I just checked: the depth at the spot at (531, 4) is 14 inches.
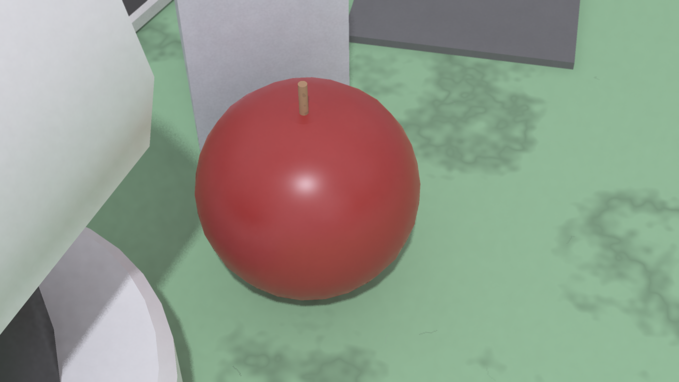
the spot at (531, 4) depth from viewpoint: 14 inches
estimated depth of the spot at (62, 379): 9 inches
